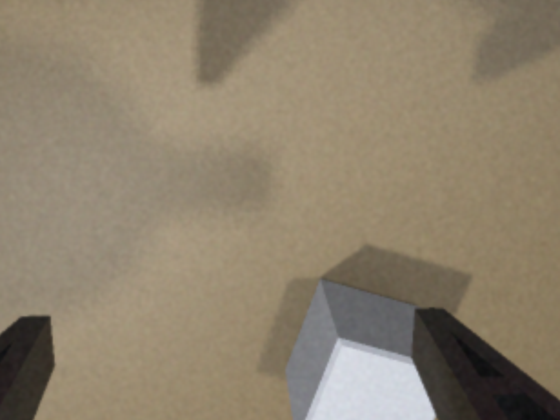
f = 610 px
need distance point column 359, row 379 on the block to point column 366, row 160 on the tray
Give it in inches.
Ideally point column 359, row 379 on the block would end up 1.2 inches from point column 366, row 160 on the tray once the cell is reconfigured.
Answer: About 2.4 inches.
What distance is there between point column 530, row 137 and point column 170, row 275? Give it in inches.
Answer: About 4.6 inches.
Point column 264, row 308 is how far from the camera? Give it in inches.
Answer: About 7.9 inches.
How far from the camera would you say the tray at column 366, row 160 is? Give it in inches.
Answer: About 7.3 inches.
